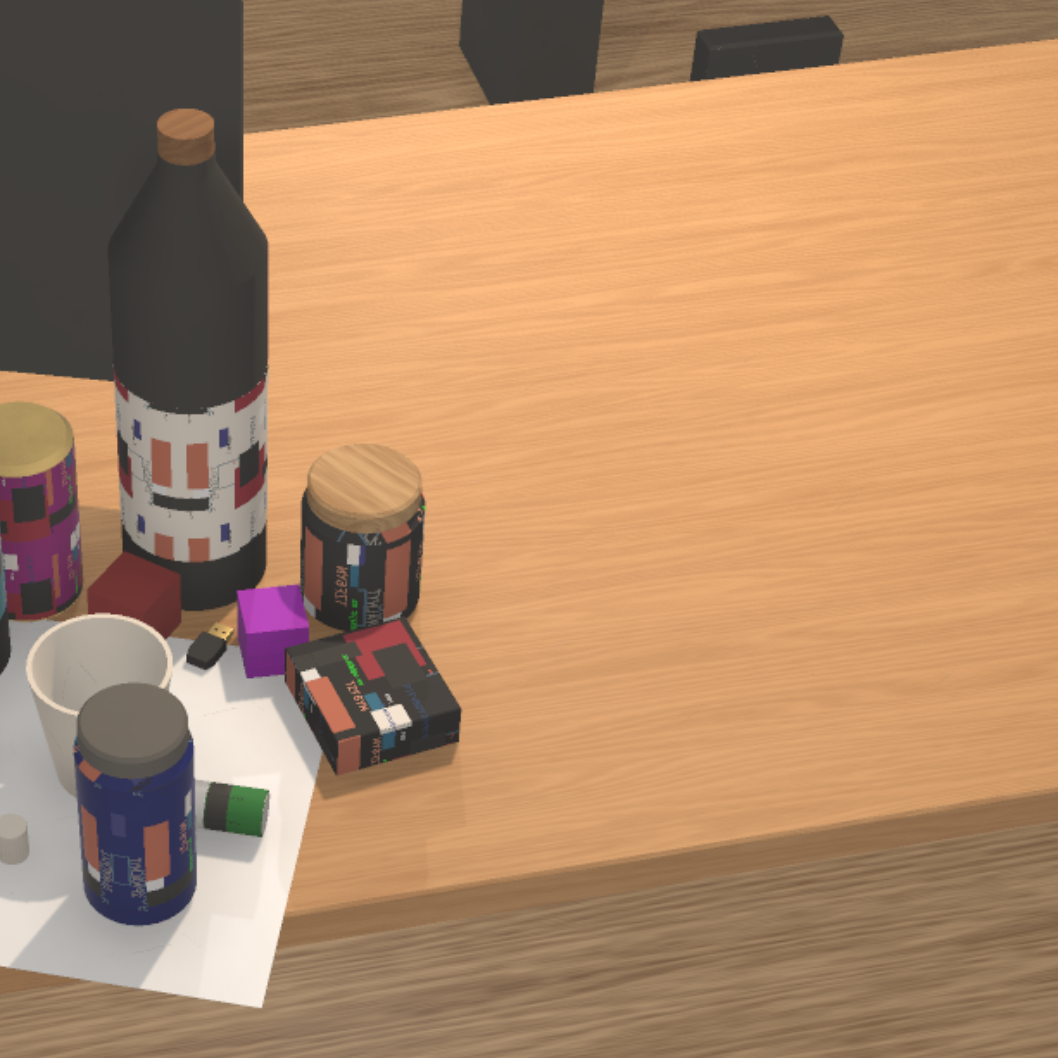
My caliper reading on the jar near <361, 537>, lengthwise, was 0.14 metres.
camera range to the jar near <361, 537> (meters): 1.79
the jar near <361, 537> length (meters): 0.14
